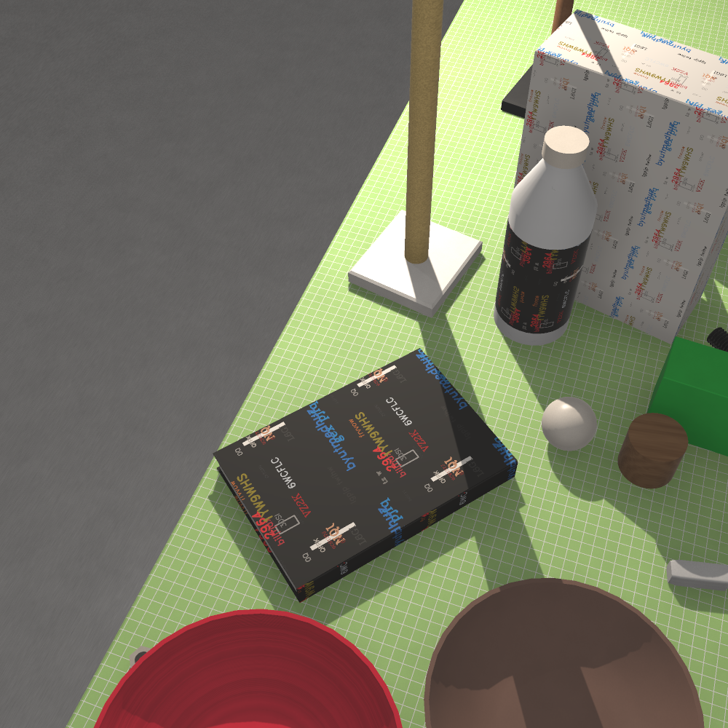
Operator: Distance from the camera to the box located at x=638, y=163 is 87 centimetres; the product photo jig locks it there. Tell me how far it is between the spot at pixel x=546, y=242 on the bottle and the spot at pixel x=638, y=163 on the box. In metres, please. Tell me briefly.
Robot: Straight line: 0.115 meters.
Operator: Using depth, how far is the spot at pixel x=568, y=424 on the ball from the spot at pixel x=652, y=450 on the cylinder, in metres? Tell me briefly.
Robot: 0.082 meters
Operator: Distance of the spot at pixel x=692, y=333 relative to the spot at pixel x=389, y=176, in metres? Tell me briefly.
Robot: Straight line: 0.438 meters.
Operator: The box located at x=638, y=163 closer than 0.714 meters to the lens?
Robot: no
